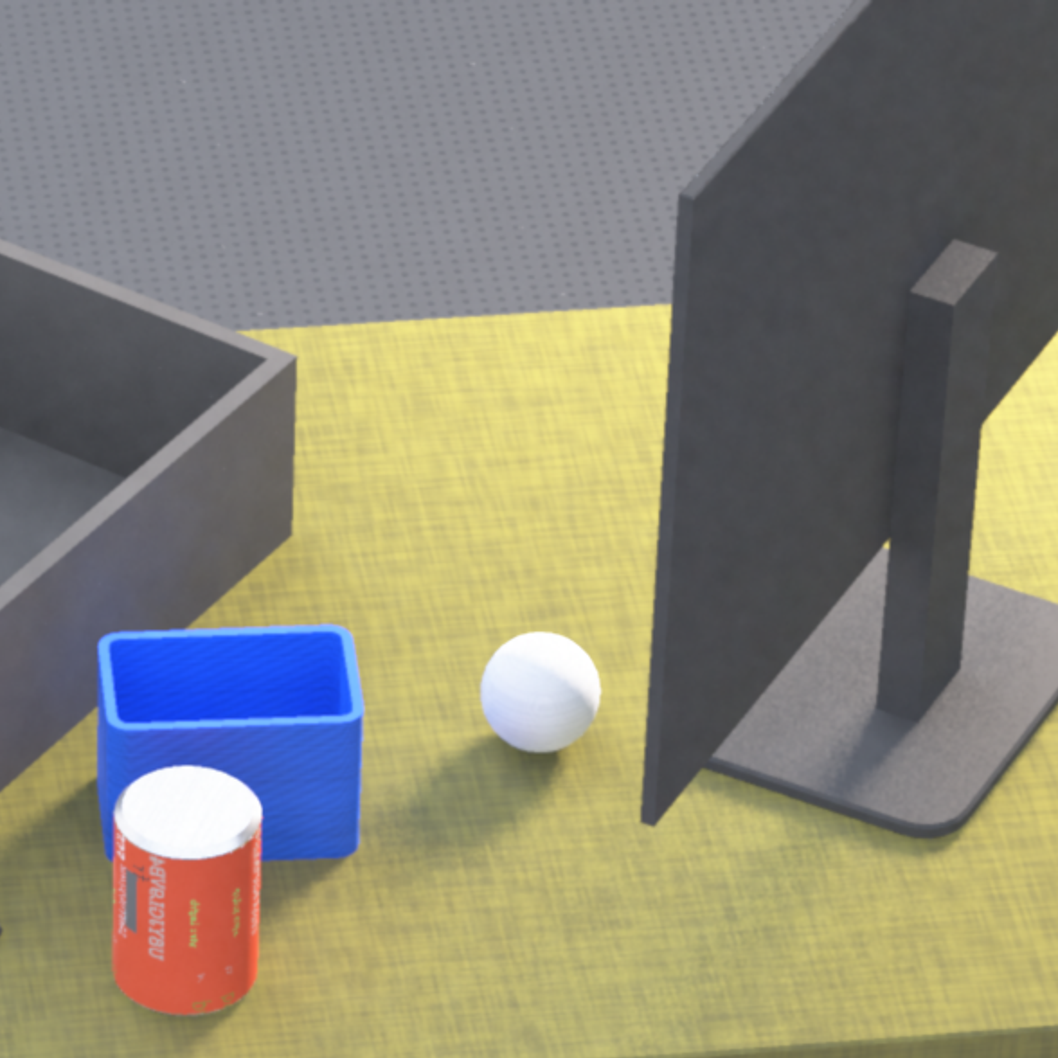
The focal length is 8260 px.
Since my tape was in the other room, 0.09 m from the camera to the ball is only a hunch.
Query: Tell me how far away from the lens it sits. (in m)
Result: 4.35 m.
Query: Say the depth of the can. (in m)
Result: 4.15 m.
